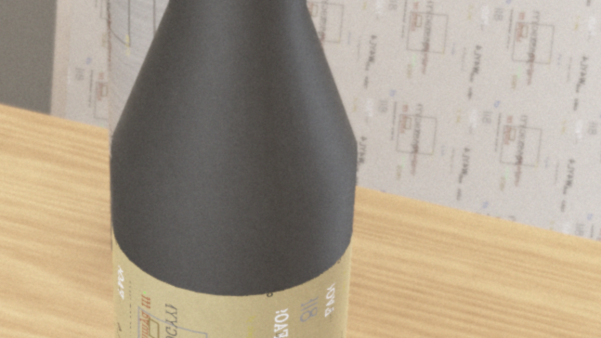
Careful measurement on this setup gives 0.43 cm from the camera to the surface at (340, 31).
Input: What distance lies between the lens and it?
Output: That 0.43 cm doesn't fit this picture. I'd estimate 114.2 cm.
